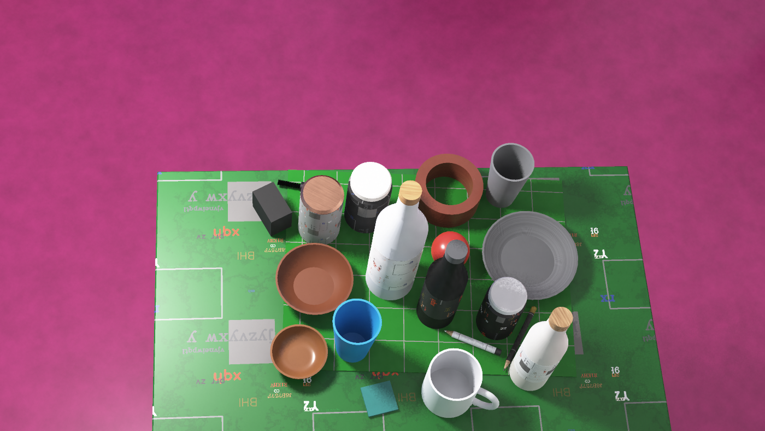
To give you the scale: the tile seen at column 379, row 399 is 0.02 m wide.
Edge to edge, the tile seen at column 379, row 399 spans 0.02 m.
